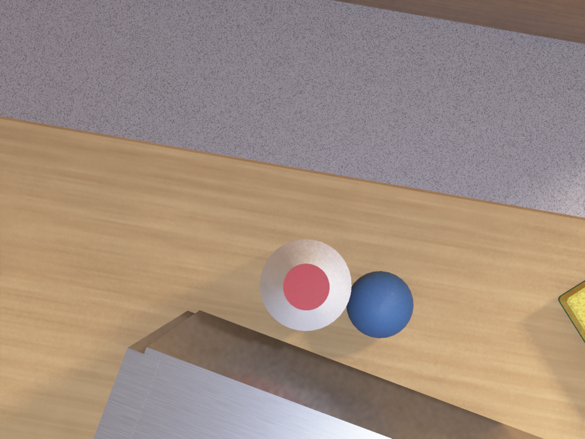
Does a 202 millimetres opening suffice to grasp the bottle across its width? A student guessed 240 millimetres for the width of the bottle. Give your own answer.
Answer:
yes
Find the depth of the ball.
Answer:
The ball sits about 1029 millimetres away.
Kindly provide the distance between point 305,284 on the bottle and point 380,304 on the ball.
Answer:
roughly 127 millimetres
